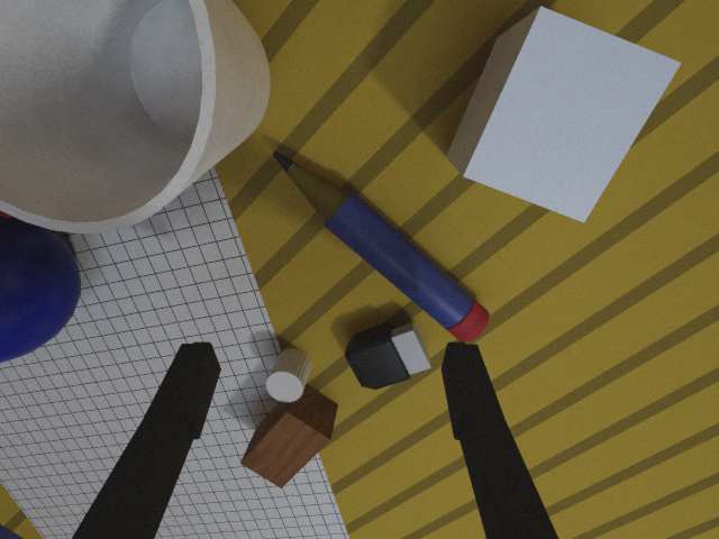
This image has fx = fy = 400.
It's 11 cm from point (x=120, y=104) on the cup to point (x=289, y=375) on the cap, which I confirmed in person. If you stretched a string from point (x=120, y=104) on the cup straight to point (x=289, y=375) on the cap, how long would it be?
You said it's 11 cm.
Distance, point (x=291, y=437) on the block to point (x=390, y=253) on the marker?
Straight line: 8.8 cm.
